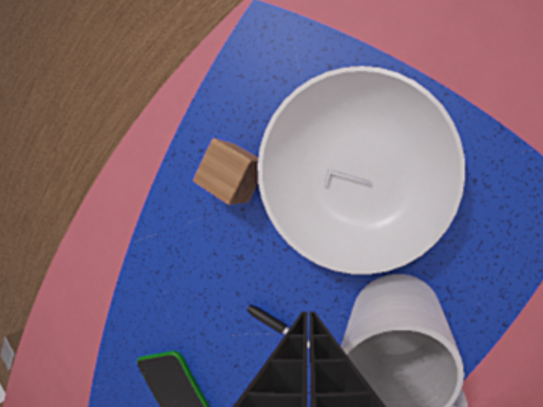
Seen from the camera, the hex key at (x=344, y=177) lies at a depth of 0.223 metres.
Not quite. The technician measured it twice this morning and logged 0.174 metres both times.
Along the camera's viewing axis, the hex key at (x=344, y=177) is 0.174 metres out.
